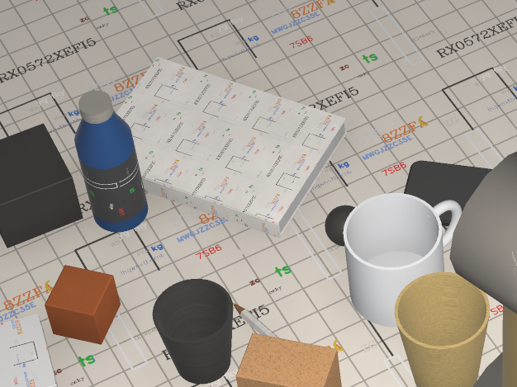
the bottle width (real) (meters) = 0.05
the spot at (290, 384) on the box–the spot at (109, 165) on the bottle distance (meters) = 0.29
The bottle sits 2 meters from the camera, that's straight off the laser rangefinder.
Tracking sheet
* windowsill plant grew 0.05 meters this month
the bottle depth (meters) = 2
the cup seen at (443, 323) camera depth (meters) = 1.96
